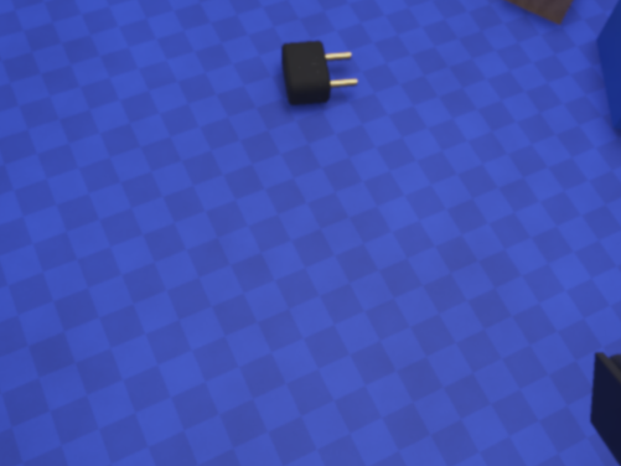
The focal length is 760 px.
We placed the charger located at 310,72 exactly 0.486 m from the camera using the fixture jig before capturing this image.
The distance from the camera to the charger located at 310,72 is 0.486 m.
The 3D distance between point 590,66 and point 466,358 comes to 0.243 m.
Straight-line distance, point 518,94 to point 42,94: 0.315 m.
